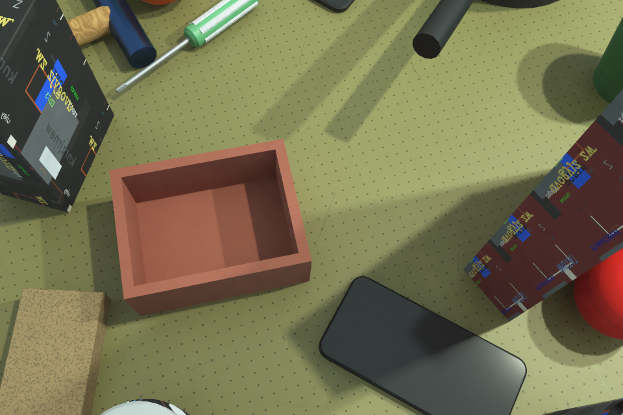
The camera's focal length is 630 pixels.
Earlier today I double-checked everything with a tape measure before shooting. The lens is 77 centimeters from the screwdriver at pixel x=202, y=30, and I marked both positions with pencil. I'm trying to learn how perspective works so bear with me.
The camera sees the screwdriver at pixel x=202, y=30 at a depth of 77 centimeters.
